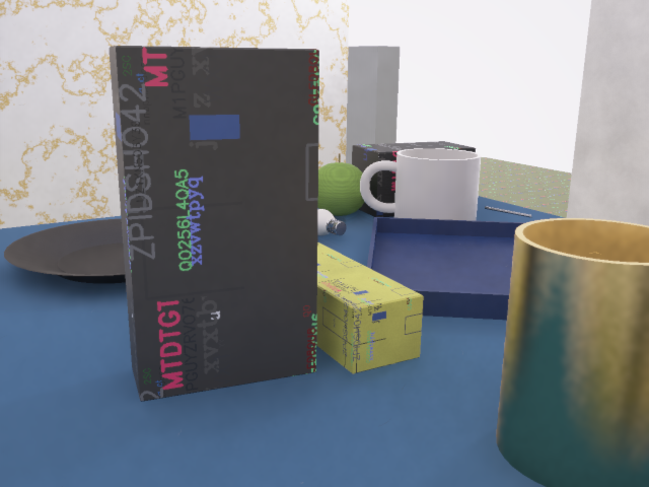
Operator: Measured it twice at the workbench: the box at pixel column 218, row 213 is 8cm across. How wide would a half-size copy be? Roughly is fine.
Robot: 4cm
